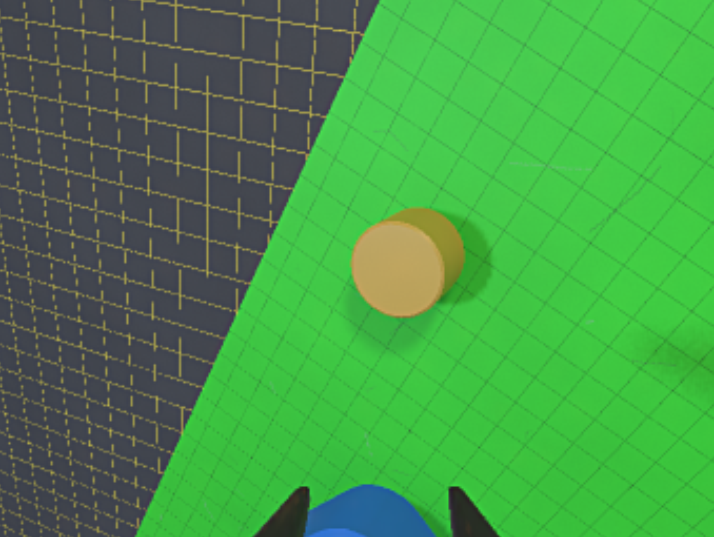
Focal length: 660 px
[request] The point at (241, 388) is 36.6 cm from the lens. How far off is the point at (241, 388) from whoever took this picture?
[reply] 36.6 cm.
